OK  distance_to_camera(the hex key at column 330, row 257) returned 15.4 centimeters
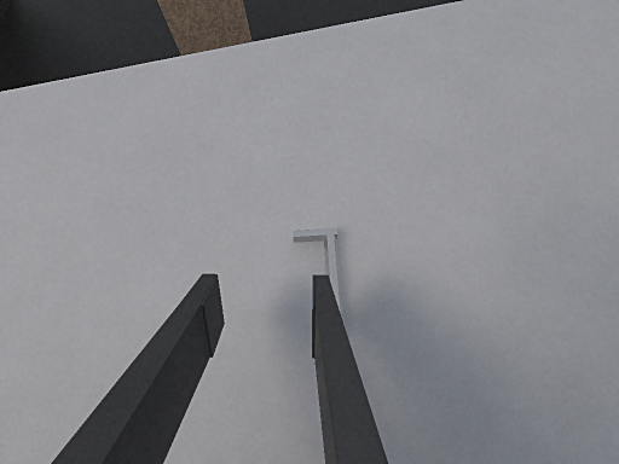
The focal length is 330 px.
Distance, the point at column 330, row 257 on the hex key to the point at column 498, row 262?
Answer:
approximately 7.9 centimeters
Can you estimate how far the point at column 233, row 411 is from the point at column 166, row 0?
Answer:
approximately 154.1 centimeters
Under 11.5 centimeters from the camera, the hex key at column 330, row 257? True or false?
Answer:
false
